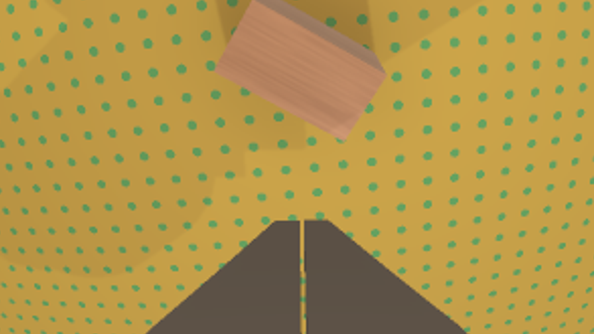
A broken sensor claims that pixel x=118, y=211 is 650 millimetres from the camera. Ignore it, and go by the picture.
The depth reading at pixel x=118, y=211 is 229 millimetres.
